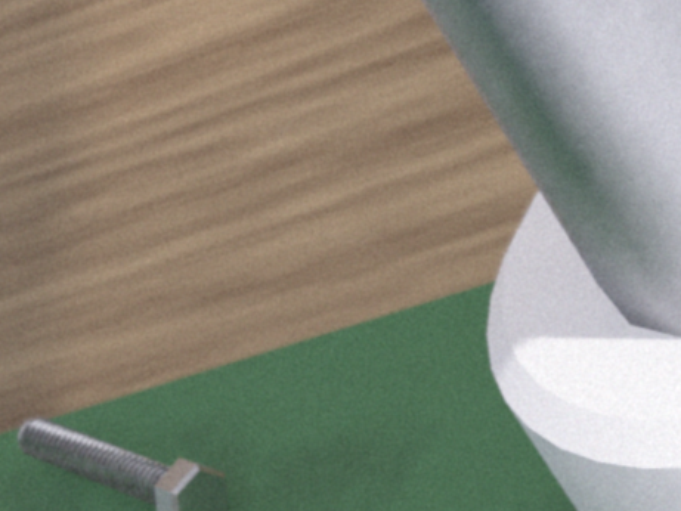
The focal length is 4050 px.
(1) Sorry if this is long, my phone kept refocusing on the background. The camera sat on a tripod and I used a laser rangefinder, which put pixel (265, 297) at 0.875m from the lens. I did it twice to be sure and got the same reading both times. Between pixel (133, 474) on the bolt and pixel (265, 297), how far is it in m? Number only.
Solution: 0.249
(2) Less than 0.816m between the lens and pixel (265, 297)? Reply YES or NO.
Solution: NO
